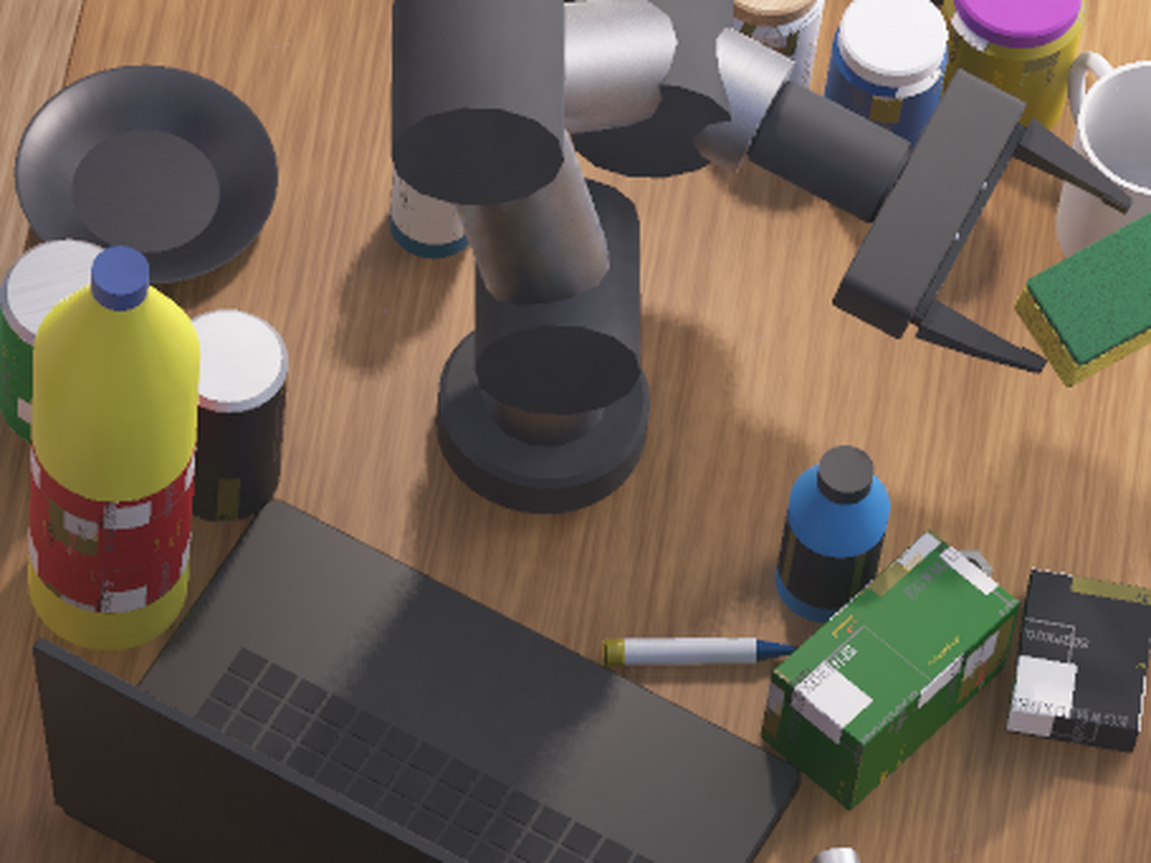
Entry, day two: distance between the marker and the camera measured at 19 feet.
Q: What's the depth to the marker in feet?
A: 19 feet
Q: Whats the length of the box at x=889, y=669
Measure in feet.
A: about 0.7 feet
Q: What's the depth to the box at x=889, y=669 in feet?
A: about 18.7 feet
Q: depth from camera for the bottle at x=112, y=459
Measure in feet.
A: about 18.3 feet
